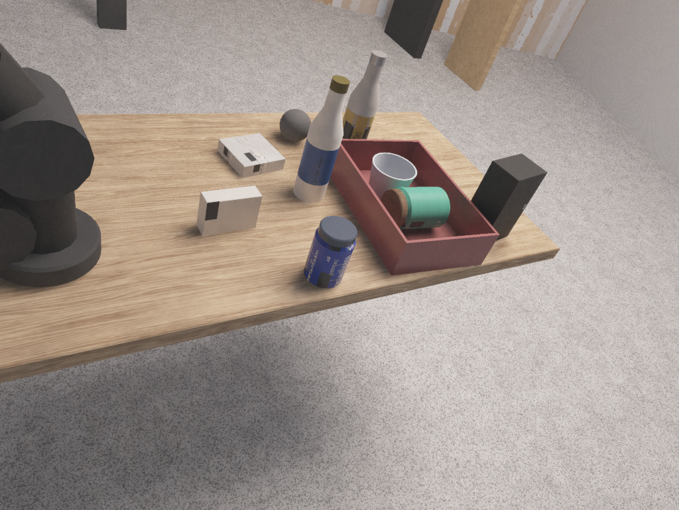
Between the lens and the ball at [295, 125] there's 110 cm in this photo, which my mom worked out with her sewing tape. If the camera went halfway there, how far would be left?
55 cm
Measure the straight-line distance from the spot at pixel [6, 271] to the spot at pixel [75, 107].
about 184 cm
